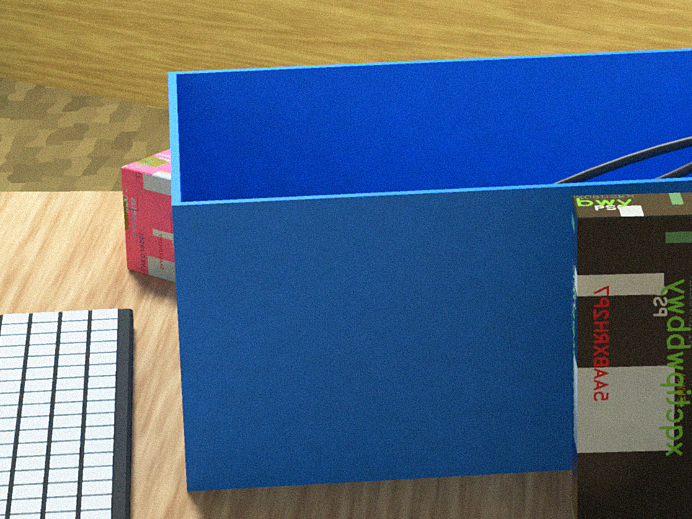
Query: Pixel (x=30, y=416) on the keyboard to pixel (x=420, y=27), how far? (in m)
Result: Approximately 3.3 m.
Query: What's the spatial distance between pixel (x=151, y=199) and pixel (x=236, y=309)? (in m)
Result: Close to 0.36 m.
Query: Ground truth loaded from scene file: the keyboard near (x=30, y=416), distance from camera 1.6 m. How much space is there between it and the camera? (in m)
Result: 1.6 m, as you mentioned.
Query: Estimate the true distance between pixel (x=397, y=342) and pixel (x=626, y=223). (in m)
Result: Straight line: 0.18 m.
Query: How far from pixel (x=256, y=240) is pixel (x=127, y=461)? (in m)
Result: It comes to 0.15 m.
